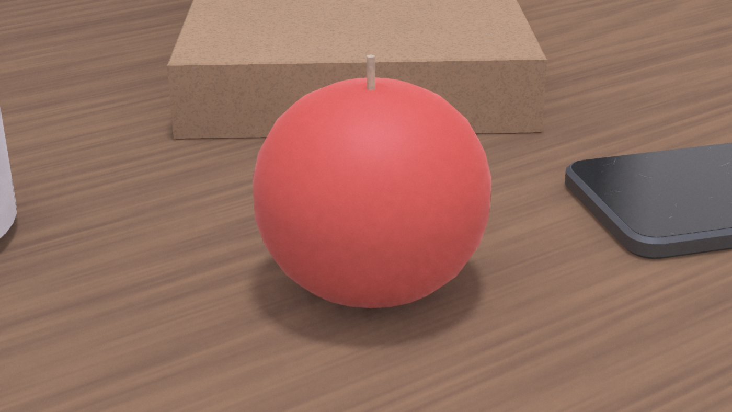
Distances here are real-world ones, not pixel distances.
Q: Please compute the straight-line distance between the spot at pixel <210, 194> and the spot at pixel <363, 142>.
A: About 12.6 centimeters.
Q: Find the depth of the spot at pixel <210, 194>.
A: The spot at pixel <210, 194> sits about 42.8 centimeters away.
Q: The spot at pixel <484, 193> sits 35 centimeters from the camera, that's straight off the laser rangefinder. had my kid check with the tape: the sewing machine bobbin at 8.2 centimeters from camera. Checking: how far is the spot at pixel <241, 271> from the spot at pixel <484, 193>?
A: It comes to 9.4 centimeters.
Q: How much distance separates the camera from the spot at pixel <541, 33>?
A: Depth: 62.5 centimeters.
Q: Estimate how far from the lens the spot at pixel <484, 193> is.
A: 35 centimeters.
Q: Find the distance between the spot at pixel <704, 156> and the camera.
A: The depth is 45.5 centimeters.
